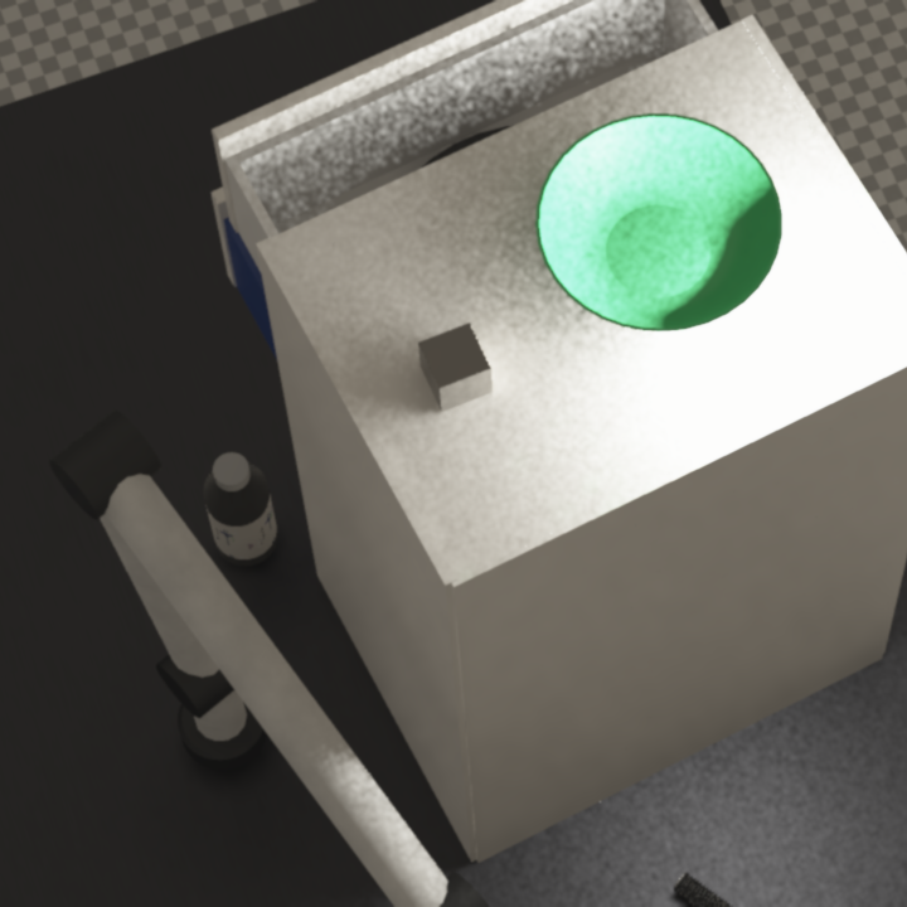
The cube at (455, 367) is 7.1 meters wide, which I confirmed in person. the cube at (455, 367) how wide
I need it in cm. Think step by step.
7.1 meters can't be right, so I'll go by the picture.
Distance: about 230.7 cm
Endpoints: (425, 379), (485, 355)
Apparent size = sqrt((485 - 425)^2 + (379 - 355)^2) = 65 px
Focal length: about 3380 px
Physical size = distance * apparent size / focal length = 230.7 * 65 / 3380 = 4.4 cm
